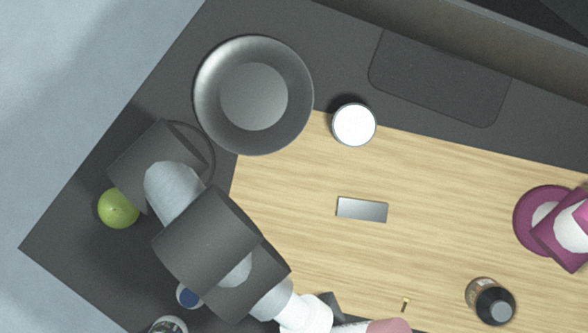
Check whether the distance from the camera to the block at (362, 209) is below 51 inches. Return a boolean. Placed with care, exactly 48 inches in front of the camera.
true
